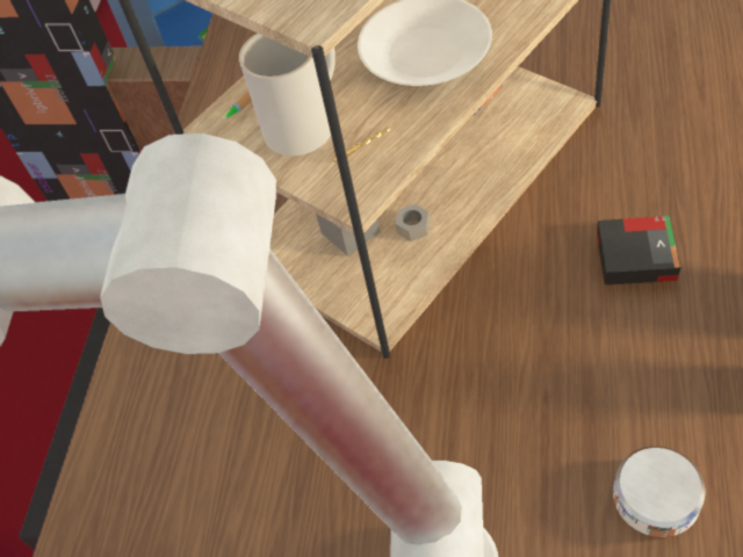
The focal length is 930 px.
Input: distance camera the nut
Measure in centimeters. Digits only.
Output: 117
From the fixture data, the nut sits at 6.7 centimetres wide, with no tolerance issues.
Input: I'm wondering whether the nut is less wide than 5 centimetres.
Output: no
